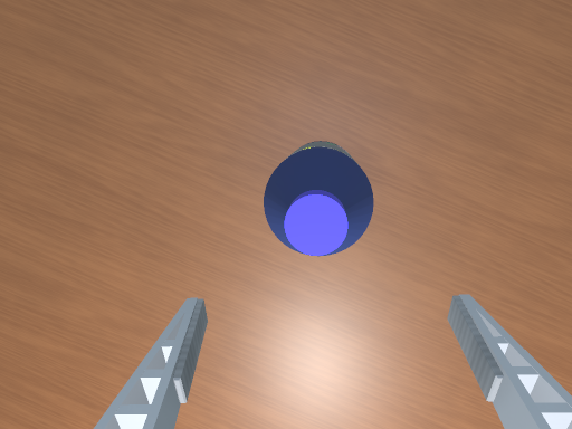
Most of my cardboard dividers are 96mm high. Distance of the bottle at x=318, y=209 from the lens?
177mm
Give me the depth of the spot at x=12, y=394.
433mm
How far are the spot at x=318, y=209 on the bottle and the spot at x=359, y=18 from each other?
211mm
